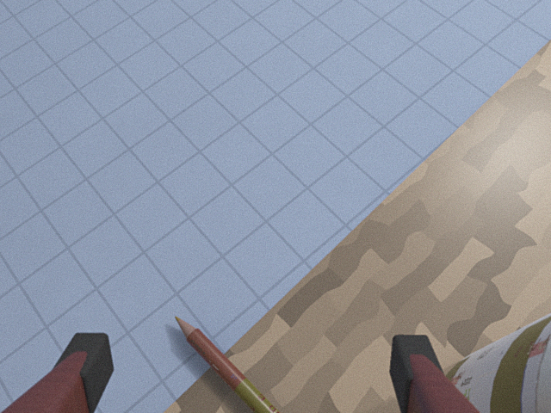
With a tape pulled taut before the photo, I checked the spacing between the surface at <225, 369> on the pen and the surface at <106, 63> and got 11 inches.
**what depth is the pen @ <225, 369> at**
roughly 11.5 inches

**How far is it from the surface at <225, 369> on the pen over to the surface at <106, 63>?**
11 inches

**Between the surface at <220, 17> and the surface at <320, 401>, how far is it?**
roughly 12.9 inches

